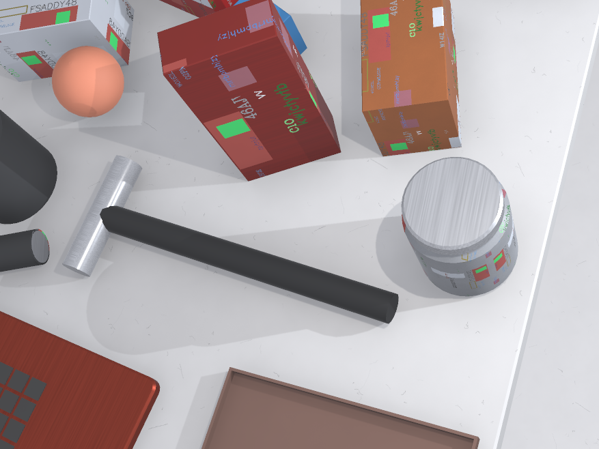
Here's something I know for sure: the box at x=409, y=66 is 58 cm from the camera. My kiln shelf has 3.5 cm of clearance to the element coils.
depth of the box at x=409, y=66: 58 cm
